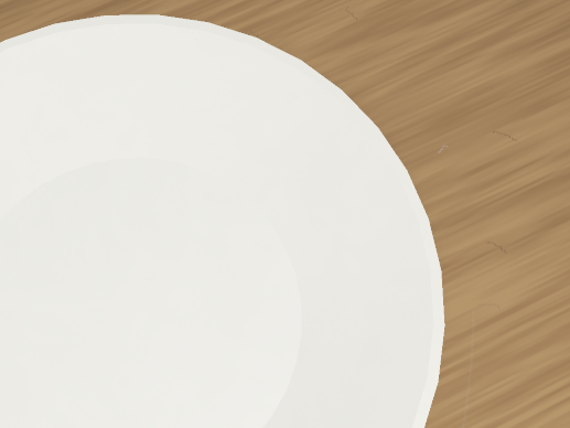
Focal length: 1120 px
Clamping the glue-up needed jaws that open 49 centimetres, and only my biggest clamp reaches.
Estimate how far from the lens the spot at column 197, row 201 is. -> ~34 centimetres
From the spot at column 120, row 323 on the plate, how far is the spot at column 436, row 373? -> ~9 centimetres
